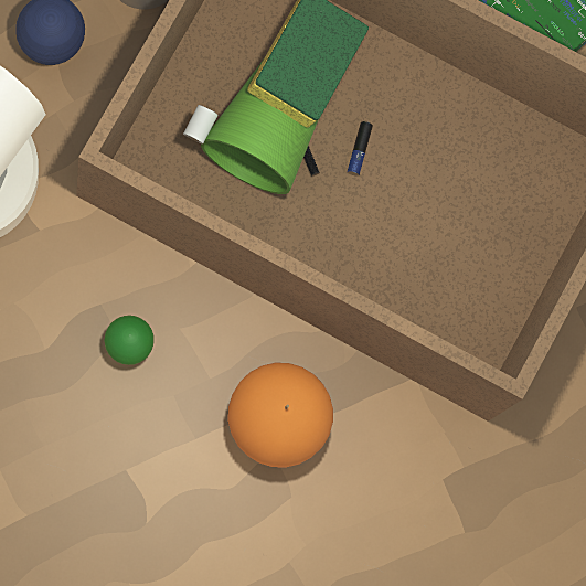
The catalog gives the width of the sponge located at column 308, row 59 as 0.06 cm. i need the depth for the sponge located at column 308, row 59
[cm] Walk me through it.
0.06 cm can't be right, so I'll go by the picture.
True span ≈ 5.9 cm
Edges: (275, 40), (341, 77)
Span in the image = √((341 - 275)² + (77 - 40)²) = 76 px
Focal length ≈ 2010 px
Distance = focal length × true span / span in the image = 2010 × 5.9 / 76 = 156.0 cm
